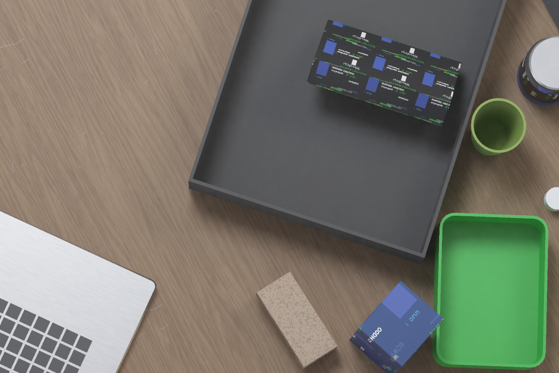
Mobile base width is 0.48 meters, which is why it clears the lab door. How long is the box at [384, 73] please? approximately 0.17 meters
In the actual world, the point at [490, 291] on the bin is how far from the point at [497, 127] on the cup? approximately 0.2 meters
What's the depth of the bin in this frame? approximately 3.06 meters
